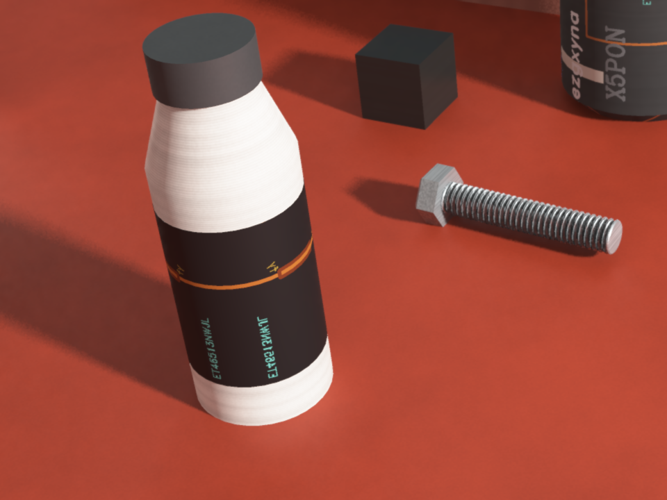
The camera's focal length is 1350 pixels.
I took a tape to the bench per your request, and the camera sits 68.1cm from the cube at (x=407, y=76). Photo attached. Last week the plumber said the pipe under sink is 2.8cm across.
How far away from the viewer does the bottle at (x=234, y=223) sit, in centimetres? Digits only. 46.8
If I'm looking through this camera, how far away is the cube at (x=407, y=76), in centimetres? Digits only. 68.1
